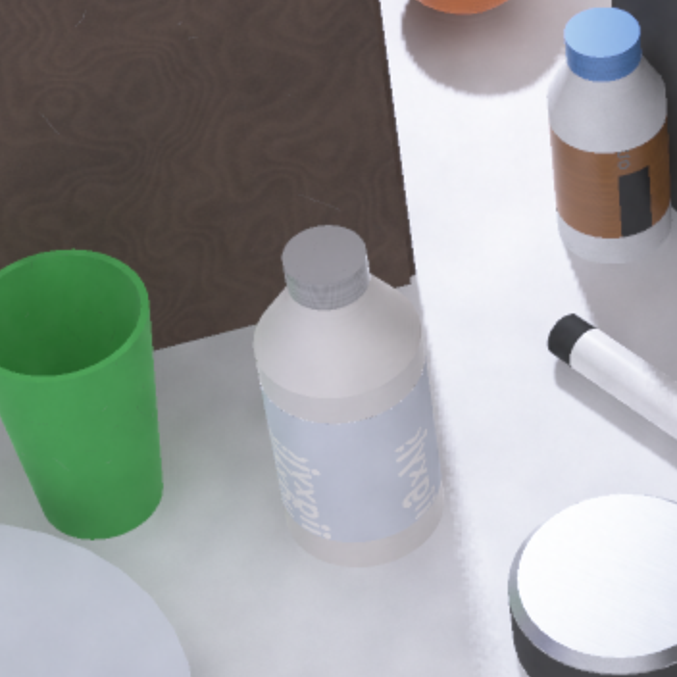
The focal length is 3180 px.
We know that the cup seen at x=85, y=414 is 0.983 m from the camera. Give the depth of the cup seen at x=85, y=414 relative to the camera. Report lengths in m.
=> 0.983 m
